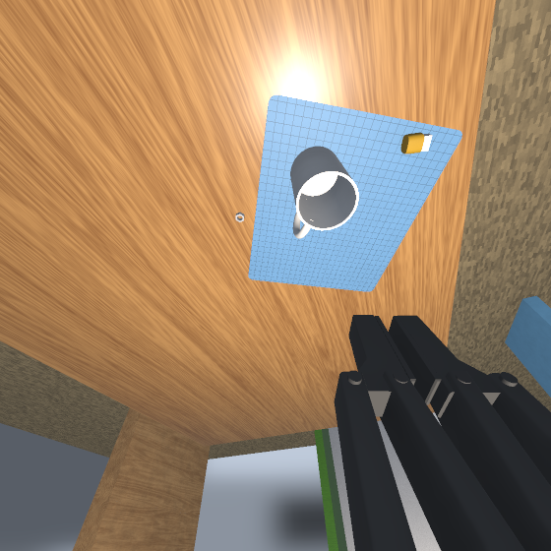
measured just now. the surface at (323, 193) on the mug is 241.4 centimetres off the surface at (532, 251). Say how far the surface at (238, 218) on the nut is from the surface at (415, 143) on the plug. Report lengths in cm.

32.8 centimetres

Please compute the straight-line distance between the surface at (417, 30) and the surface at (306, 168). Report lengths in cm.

22.2 centimetres

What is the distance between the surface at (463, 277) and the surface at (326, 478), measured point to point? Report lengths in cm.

188.8 centimetres

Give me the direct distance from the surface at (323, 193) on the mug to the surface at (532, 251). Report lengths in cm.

241.4 centimetres

